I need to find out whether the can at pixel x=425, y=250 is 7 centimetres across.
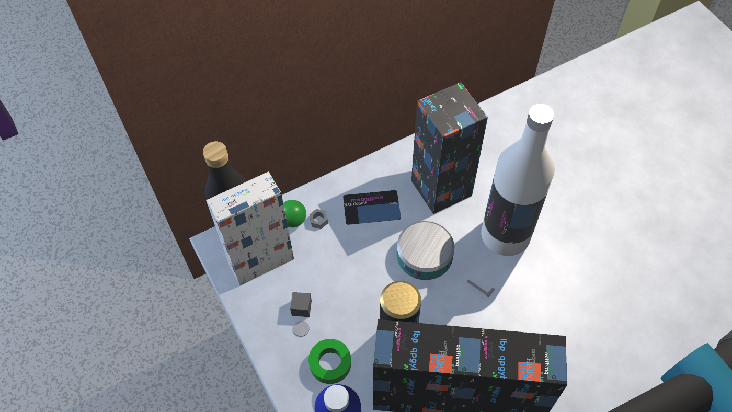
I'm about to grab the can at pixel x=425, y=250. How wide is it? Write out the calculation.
Depth ~ 115.5 cm
Endpoints: (397, 250), (454, 250)
Size in the image = 454 - 397 = 57 px
Focal length ~ 790 px
Real size = depth * size in the image / focal length = 115.5 * 57 / 790 = 8.3 cm
